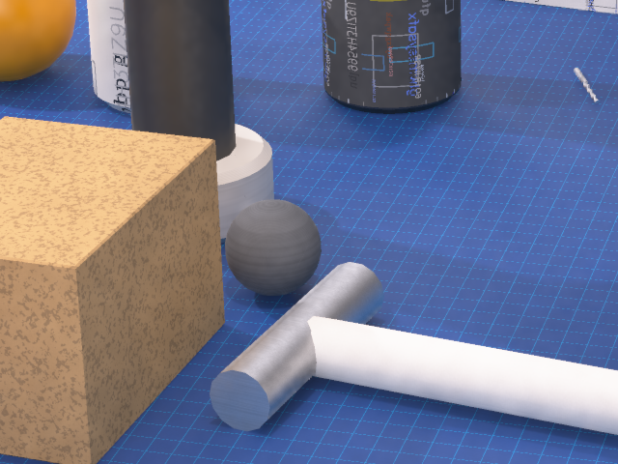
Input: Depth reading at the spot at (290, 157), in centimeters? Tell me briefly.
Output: The spot at (290, 157) is at a depth of 122.2 centimeters.
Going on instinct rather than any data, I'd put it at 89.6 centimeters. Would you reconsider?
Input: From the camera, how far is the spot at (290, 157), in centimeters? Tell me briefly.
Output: The spot at (290, 157) has a depth from the camera of 122.2 centimeters.
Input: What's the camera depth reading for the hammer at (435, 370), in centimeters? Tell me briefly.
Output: Seen from the camera, the hammer at (435, 370) lies at a depth of 96 centimeters.
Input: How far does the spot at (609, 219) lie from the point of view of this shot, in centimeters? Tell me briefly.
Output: The depth of the spot at (609, 219) is 113.6 centimeters.
